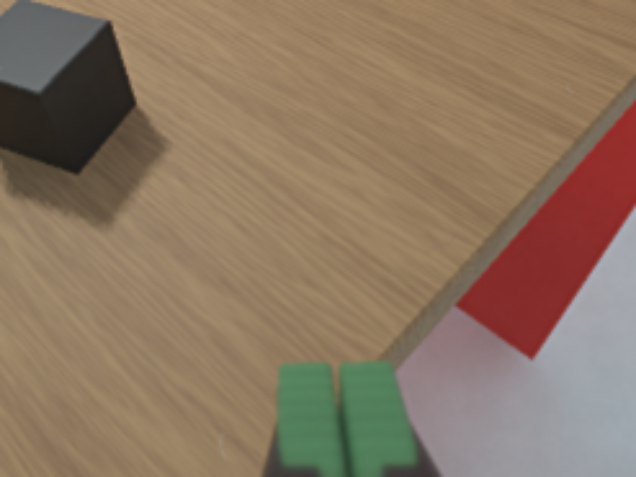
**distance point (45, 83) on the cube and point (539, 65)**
21.1 centimetres.

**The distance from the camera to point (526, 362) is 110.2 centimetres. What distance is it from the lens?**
110.2 centimetres.

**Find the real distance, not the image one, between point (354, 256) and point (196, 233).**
6 centimetres.

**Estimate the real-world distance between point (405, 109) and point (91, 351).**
16.1 centimetres.

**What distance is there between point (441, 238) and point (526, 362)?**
94.6 centimetres.

